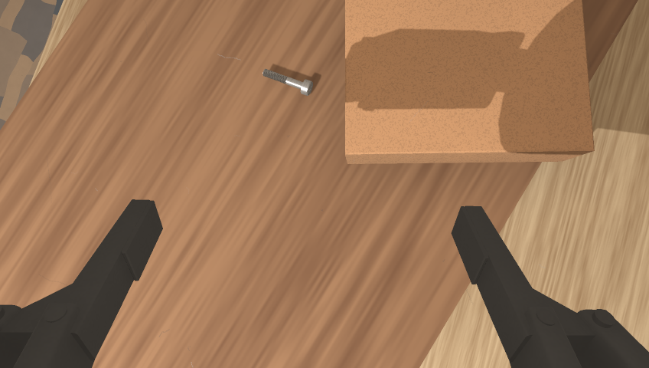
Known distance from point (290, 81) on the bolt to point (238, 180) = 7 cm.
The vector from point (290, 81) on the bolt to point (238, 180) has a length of 7 cm.
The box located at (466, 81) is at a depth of 19 cm.
